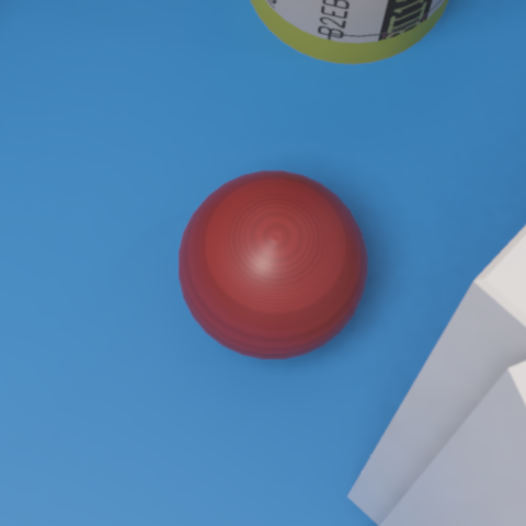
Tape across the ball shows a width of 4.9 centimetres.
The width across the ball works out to 4.9 centimetres.
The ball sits 39.3 centimetres from the camera.
